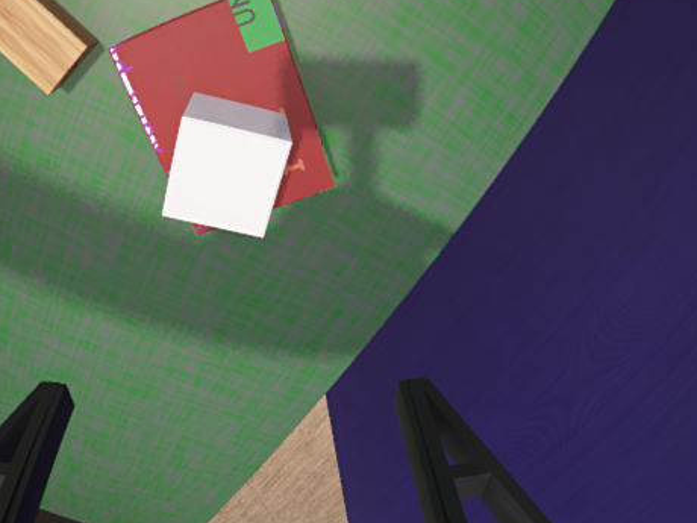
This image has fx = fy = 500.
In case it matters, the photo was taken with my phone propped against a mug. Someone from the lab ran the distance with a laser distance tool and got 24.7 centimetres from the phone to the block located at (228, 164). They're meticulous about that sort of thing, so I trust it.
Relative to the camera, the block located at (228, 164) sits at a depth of 24.7 centimetres.
